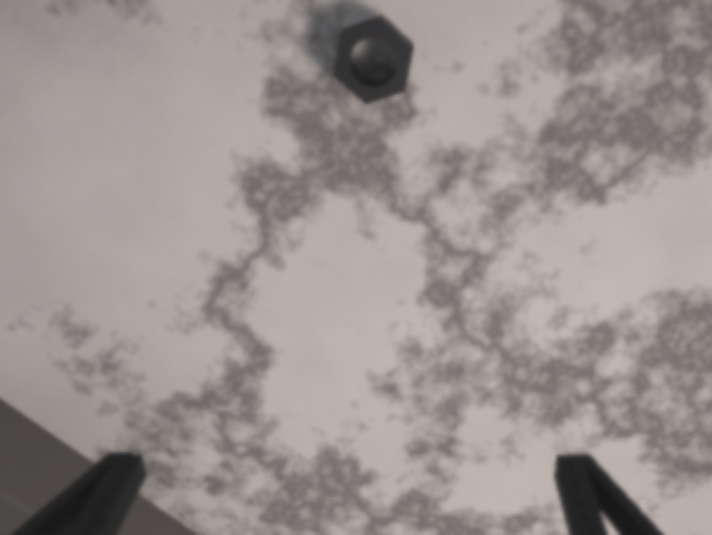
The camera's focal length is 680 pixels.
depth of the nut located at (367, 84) Depth: 182 mm.
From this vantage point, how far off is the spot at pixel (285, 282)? It's roughly 220 mm from the lens.
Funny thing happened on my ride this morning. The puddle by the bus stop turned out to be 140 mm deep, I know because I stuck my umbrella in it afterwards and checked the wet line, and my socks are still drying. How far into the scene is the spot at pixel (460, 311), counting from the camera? Estimated at 219 mm.
